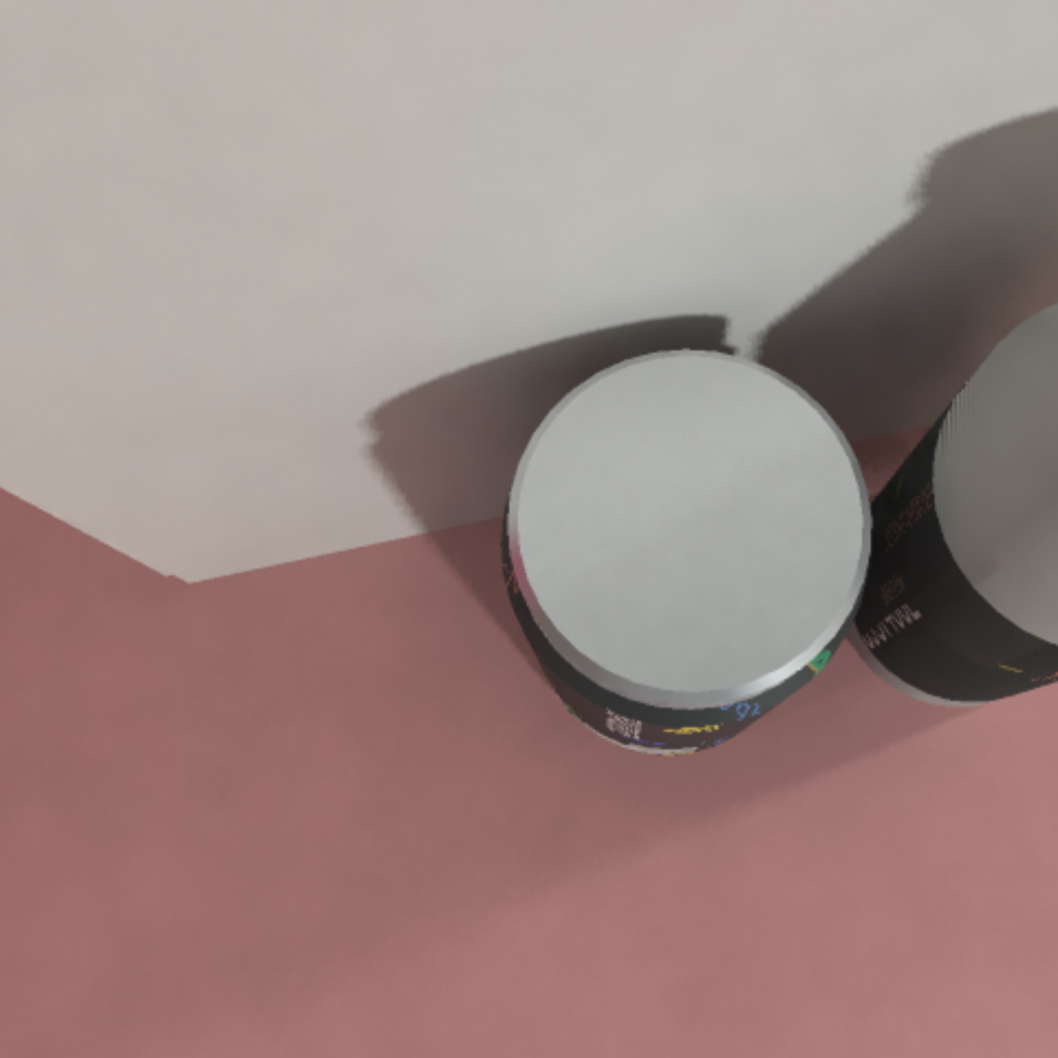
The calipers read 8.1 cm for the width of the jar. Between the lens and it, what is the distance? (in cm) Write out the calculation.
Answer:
Real size ≈ 8.1 cm (as stated)
Endpoints: (521, 627), (856, 459)
Apparent size = √((856 - 521)² + (627 - 459)²) = 375 px
Focal length ≈ 1260 px
Distance from the camera = focal length · real size / apparent size = 1260 · 8.1 / 375 = 27.2 cm
